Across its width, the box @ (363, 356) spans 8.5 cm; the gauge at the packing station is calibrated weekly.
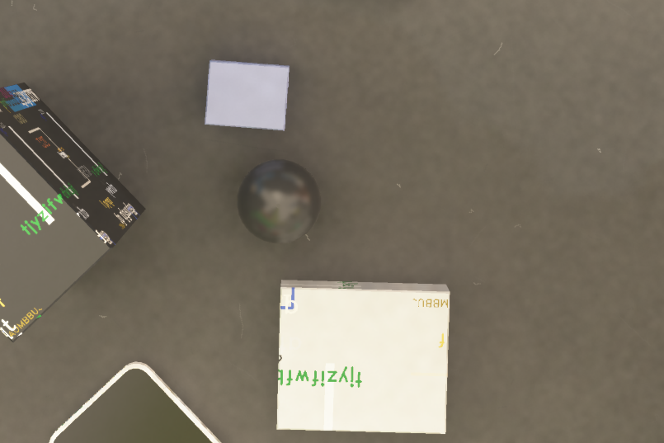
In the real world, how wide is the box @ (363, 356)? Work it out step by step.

Actual span ≈ 8.5 cm (given)
So the width is 8.5 cm.
